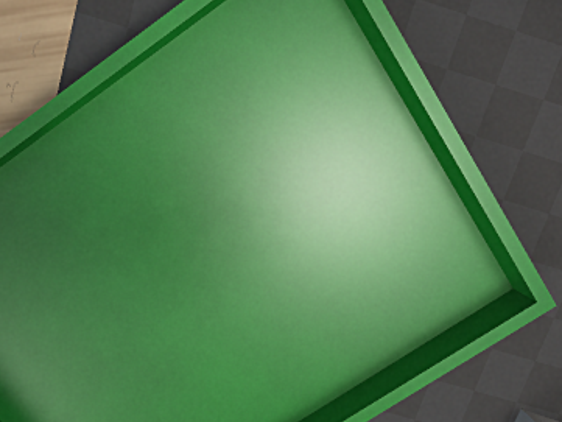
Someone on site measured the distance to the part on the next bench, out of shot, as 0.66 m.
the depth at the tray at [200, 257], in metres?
~0.28 m
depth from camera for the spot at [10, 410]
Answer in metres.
~0.28 m
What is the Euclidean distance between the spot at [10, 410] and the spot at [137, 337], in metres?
~0.069 m
